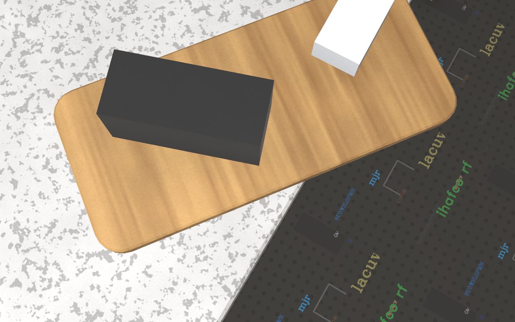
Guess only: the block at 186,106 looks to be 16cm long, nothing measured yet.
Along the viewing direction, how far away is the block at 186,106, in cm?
27.2cm

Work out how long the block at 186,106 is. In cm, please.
7.2cm

